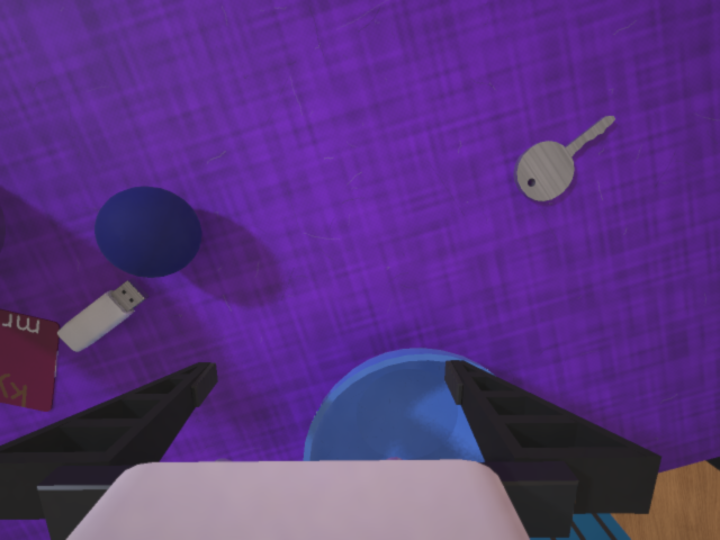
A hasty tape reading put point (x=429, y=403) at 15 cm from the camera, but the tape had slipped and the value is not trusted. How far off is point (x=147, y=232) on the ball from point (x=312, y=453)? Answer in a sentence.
Going straight from point (x=147, y=232) on the ball to point (x=312, y=453) covers 12 cm.
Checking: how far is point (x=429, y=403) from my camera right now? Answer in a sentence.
The distance from the camera to point (x=429, y=403) is 19 cm.
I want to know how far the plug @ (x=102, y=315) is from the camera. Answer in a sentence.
Measured from the camera, the plug @ (x=102, y=315) is 17 cm away.
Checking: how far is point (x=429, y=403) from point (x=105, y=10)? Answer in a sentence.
In the real scene, point (x=429, y=403) and point (x=105, y=10) are separated by 24 cm, point to point.
